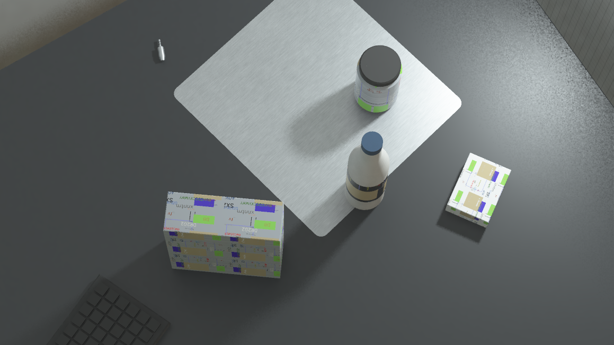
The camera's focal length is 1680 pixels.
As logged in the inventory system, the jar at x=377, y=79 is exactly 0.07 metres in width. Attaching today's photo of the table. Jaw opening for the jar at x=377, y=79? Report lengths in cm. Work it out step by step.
Real size ≈ 7.0 cm (from the question)
There's nothing to calculate: the width is 7.0 cm.
